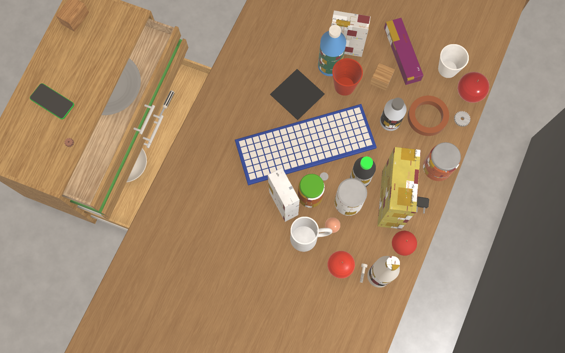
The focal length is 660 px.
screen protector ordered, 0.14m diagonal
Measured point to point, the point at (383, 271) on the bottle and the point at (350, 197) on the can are 0.21m apart.
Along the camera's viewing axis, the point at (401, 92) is 1.83m out.
